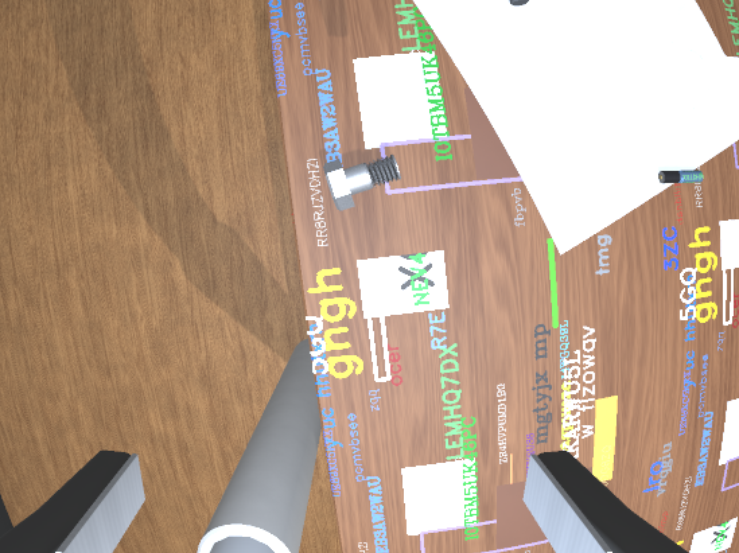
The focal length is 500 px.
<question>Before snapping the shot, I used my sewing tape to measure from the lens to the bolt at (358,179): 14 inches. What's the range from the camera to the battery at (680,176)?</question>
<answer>14.7 inches from the camera.</answer>
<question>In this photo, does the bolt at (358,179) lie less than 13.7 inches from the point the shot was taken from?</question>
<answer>no</answer>
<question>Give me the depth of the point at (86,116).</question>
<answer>40.6 inches from the camera.</answer>
